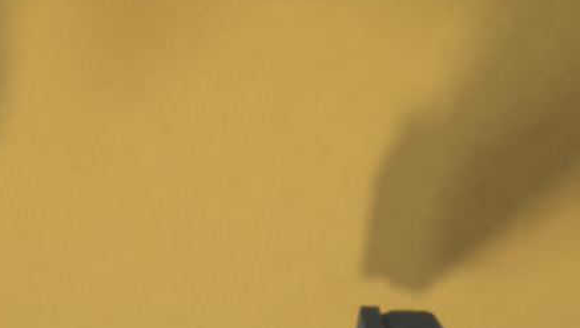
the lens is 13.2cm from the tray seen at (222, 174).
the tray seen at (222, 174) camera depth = 13.2cm
